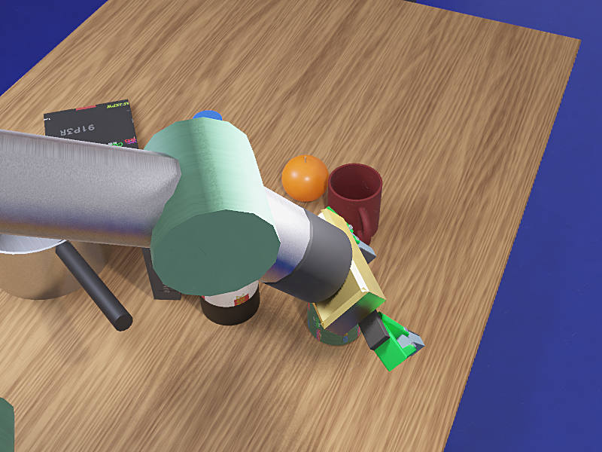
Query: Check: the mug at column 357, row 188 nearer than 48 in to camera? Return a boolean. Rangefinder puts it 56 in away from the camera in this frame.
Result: false
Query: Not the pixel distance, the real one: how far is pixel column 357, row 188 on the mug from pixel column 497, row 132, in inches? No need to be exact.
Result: around 15 in
